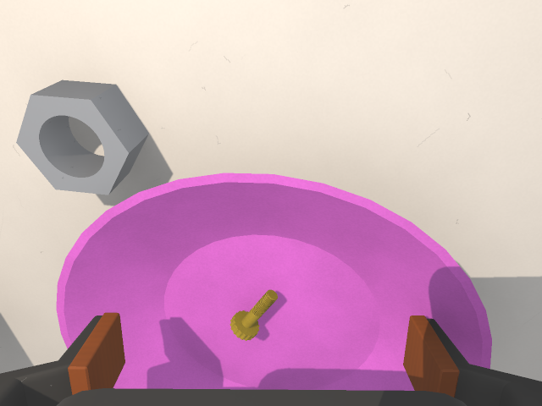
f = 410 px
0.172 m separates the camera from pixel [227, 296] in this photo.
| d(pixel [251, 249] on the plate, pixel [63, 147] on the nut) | 0.075 m |
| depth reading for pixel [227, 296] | 0.172 m |
